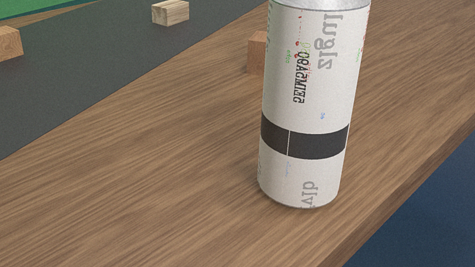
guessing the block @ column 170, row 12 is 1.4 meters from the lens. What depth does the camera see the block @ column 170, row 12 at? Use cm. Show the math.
True size ≈ 5.6 cm
Edge pixels: (152, 17), (188, 7)
Size in pixels = √((188 - 152)² + (17 - 7)²) = 37 px
Focal length ≈ 420 px
Distance from the camera = focal length · true size / size in pixels = 420 · 5.6 / 37 = 63.6 cm
